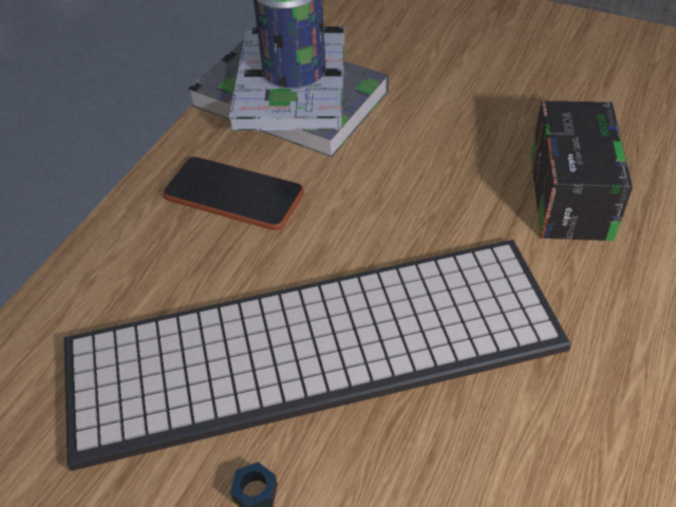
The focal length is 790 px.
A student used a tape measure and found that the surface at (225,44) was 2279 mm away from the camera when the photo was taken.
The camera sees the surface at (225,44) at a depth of 2279 mm.
